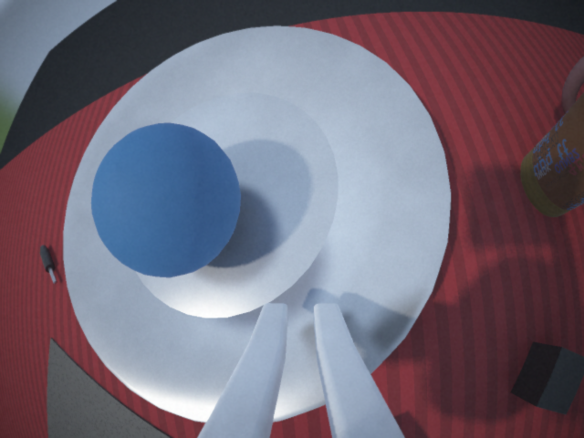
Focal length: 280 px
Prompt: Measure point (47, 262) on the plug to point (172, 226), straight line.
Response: ~19.4cm

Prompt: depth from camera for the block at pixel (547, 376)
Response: ~7.3cm

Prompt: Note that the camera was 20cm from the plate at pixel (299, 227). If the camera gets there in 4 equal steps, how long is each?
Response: 5cm

